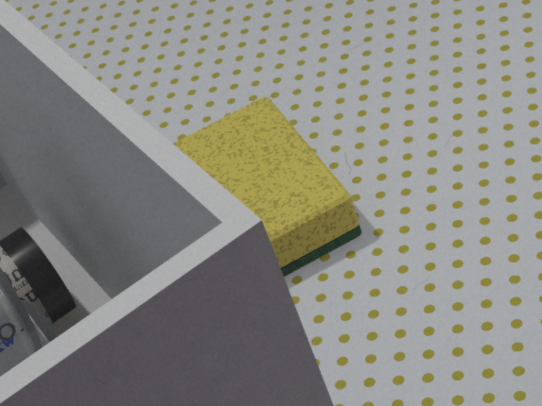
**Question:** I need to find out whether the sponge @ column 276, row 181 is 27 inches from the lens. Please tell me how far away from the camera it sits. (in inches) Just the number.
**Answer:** 26

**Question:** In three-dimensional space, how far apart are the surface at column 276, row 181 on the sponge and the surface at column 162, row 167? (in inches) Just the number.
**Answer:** 10.7

